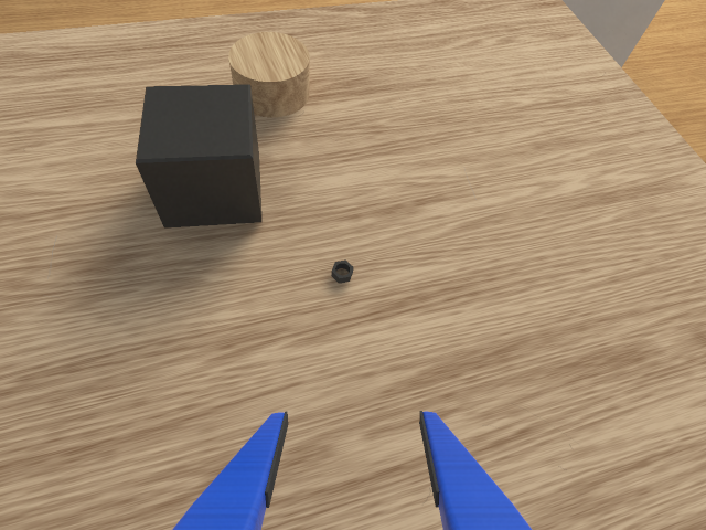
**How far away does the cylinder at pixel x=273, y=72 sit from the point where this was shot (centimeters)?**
26.9 centimeters

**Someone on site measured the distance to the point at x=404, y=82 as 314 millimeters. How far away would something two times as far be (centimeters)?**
62.8 centimeters

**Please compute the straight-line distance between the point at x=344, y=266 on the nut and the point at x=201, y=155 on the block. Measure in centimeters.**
8.4 centimeters

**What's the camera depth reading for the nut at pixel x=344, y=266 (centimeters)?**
23.3 centimeters

